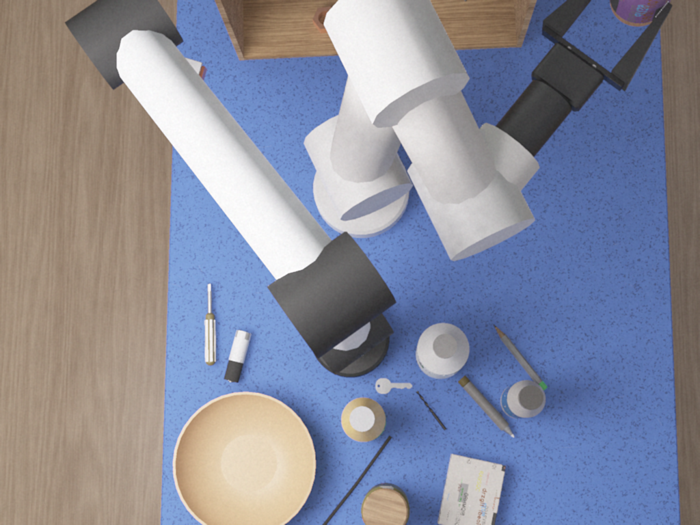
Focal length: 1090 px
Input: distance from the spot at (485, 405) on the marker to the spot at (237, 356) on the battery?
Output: approx. 343 mm
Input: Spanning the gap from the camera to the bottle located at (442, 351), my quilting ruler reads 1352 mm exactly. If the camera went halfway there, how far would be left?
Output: 676 mm
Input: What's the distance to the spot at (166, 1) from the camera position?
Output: approx. 2263 mm
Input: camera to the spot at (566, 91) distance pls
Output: approx. 1180 mm
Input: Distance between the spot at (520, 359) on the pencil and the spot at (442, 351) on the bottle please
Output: approx. 179 mm
